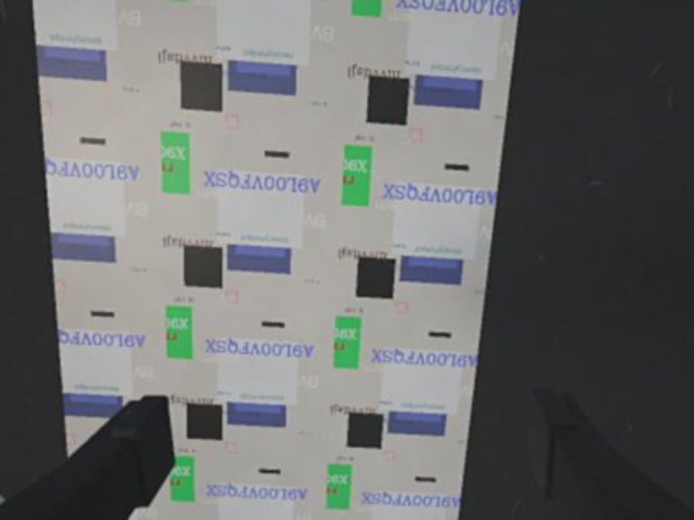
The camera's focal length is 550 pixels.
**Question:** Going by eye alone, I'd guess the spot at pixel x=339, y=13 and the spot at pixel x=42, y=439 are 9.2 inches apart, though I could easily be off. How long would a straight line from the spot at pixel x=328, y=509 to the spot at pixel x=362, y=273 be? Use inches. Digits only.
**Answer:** 5.3

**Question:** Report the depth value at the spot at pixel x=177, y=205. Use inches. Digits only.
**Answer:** 10.5

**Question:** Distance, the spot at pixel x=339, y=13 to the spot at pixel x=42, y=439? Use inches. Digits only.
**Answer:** 10.3

